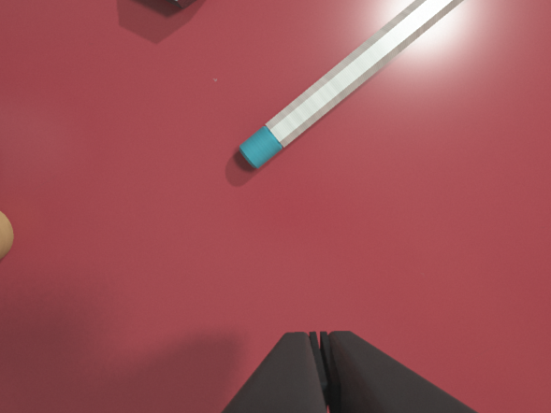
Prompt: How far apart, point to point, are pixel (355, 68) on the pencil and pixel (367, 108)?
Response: Roughly 0.018m.

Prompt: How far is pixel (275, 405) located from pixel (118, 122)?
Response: Roughly 0.144m.

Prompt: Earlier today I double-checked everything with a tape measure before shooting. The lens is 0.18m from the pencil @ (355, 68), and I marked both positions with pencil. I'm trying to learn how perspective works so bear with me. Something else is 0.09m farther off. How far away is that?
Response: 0.27m.

